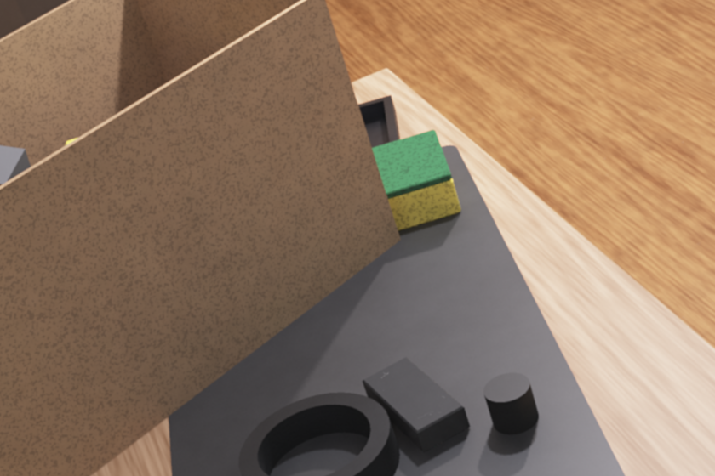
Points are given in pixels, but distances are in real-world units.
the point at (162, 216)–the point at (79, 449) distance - 17.1 cm.
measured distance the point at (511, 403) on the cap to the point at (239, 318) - 25.1 cm.
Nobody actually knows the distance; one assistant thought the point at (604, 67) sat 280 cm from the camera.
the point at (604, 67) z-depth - 301.2 cm.
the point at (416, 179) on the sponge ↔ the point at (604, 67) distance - 190 cm.
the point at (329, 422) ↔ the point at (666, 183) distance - 167.6 cm.
